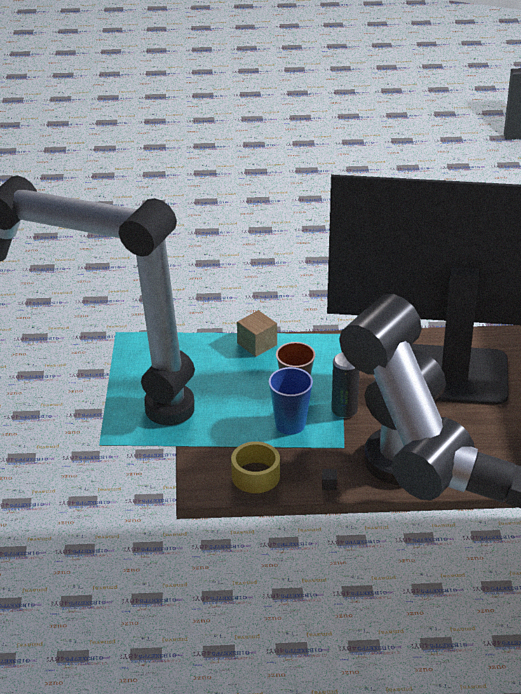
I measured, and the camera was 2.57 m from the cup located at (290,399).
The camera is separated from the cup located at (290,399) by 2.57 m.
